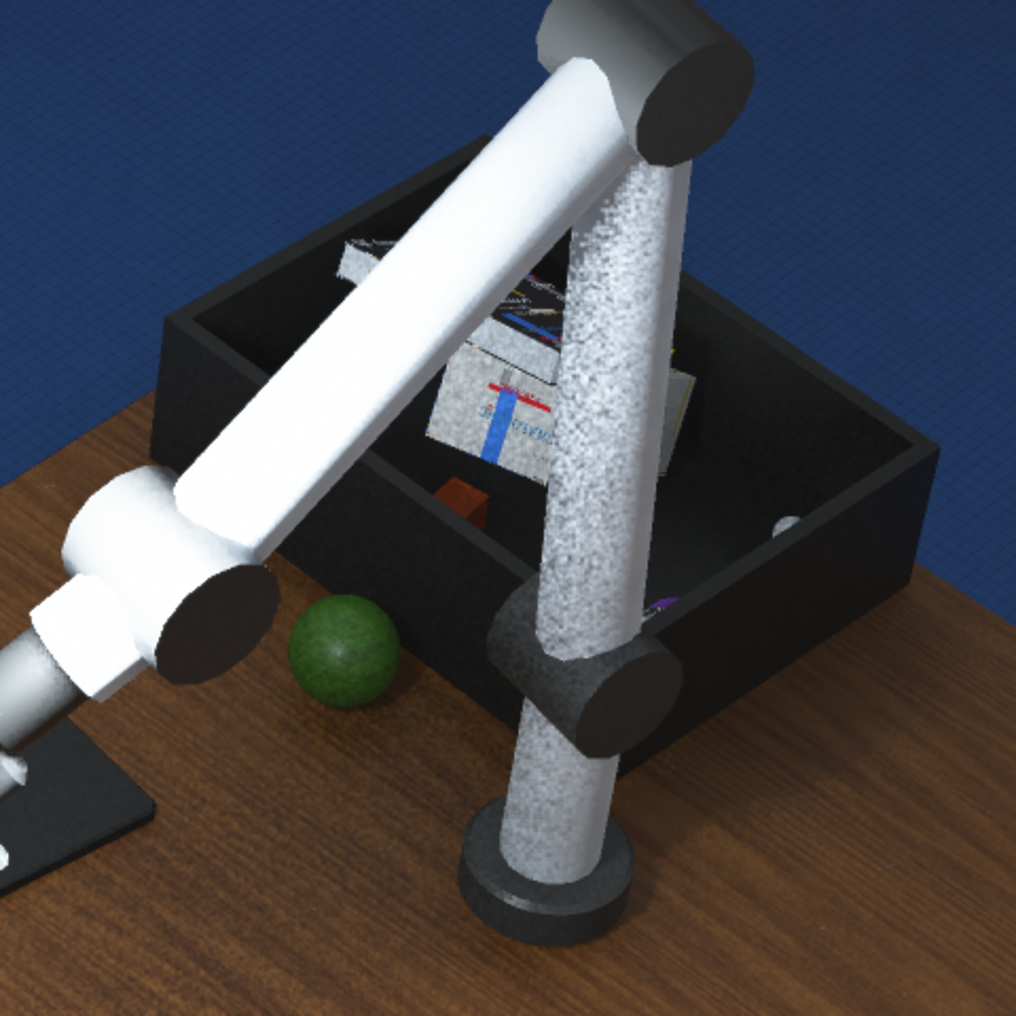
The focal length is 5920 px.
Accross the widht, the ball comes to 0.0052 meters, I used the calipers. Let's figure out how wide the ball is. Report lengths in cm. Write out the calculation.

0.0052 meters can't be right, so I'll go by the picture.
Depth ≈ 366.1 cm
Opposite edges: (288, 650), (398, 650)
Size in the image = 398 − 288 = 110 px
Physical size = depth × size in the image / focal length = 366.1 × 110 / 5920 = 6.8 cm
